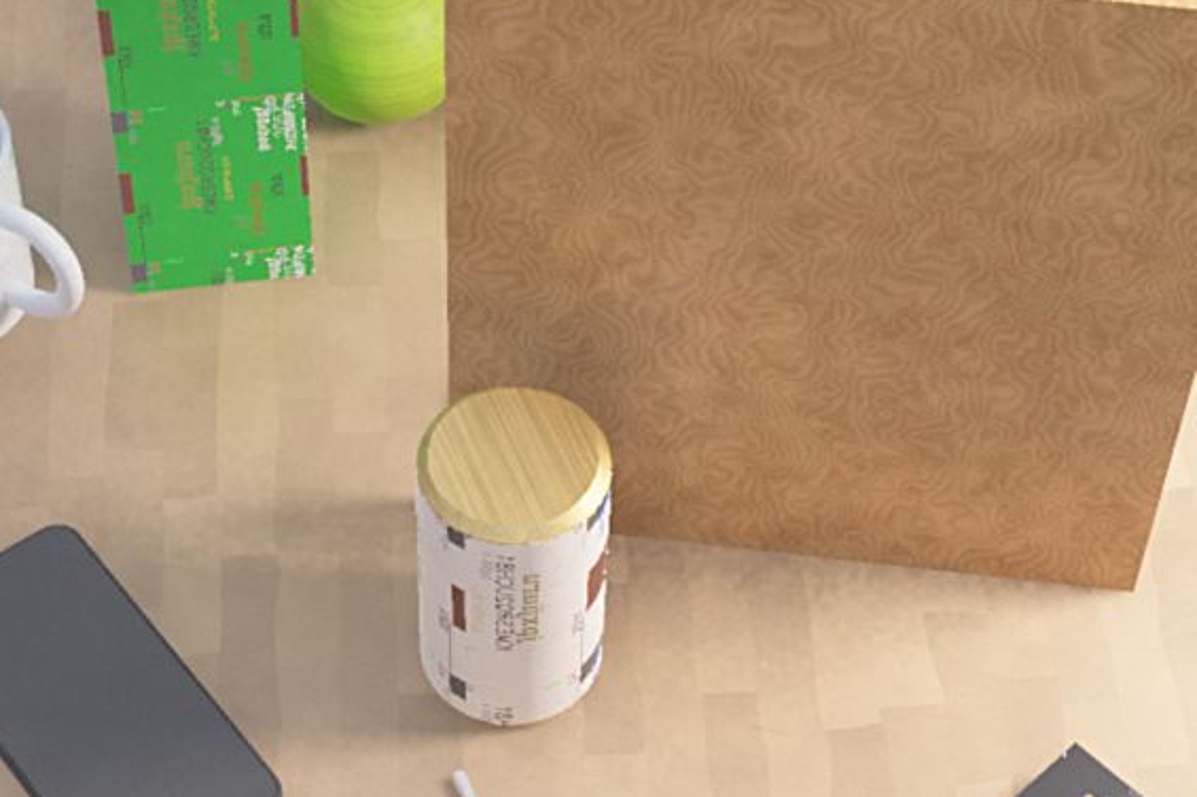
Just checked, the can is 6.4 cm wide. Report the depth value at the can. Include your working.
Real size = 6.4 cm (given)
Endpoints: (418, 555), (604, 555)
Apparent size = 604 - 418 = 186 px
Focal length: about 3210 px
Distance from the camera = focal length * real size / apparent size = 3210 * 6.4 / 186 = 110.5 cm
